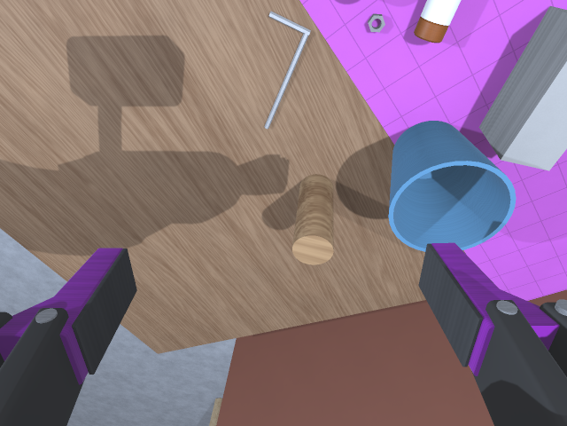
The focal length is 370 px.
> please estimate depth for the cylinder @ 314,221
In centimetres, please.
27.5
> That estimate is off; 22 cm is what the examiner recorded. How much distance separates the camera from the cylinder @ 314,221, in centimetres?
22
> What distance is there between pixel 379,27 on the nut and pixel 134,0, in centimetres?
13.3
